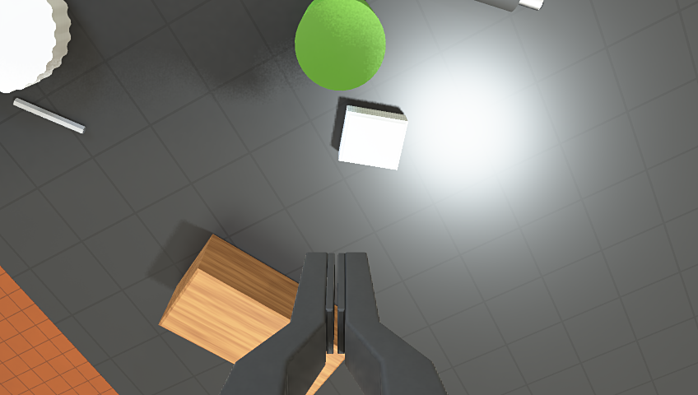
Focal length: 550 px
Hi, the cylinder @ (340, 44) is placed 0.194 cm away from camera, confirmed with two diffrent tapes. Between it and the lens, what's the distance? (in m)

Roughly 0.194 m. The 0.194 cm figure must have the wrong number or unit.

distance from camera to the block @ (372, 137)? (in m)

about 0.238 m

